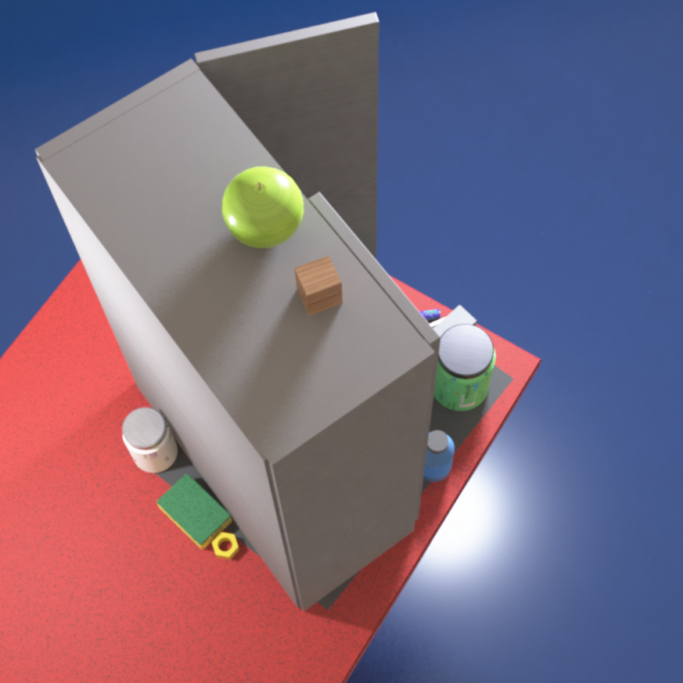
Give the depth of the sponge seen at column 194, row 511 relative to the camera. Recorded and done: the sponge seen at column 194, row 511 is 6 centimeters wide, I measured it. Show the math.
Real span = 6.0 cm (from the question)
Edge pixels: (178, 526), (210, 495)
Span in pixels = sqrt((210 - 178)**2 + (526 - 495)**2) = 45 px
Focal length ~ 1300 px
Distance = focal length * real span / span in pixels = 1300 * 6.0 / 45 = 173.3 cm
